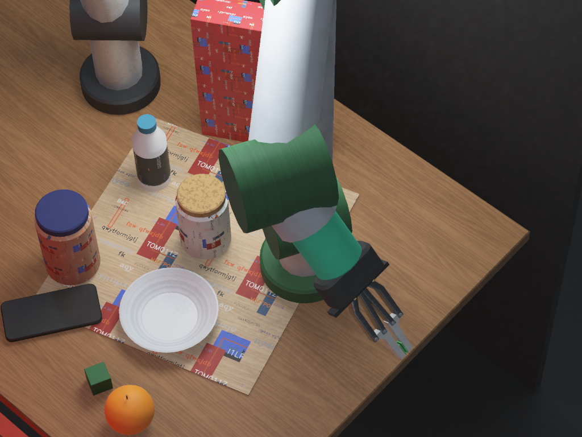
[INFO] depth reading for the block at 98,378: 2.55 m.
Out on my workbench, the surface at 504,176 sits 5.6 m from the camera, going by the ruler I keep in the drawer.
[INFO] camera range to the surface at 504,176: 5.6 m.
